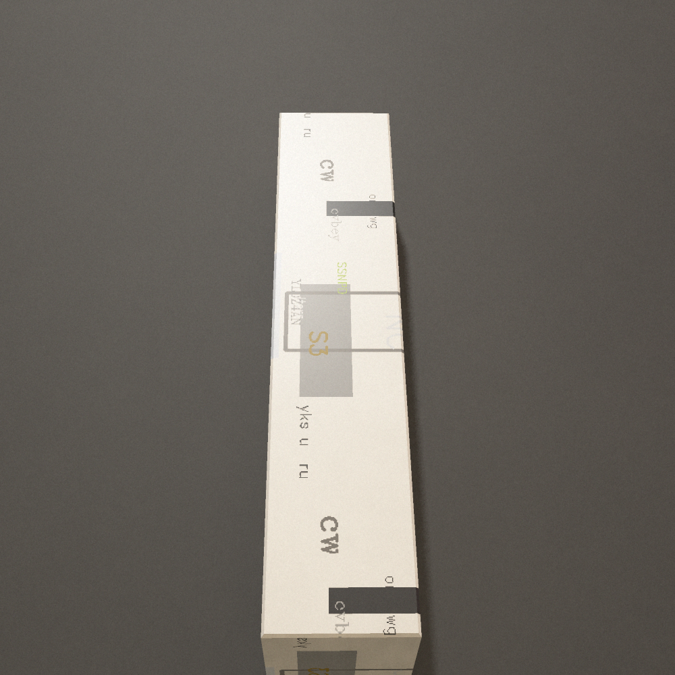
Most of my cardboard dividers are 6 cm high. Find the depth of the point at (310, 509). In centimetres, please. 26.2
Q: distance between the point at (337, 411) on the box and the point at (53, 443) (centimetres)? 10.1
